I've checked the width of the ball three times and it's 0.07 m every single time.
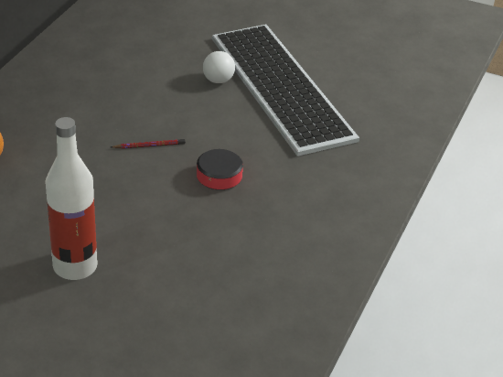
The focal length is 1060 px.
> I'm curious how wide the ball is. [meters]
0.07 m.
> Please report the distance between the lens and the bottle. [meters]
1.85 m.
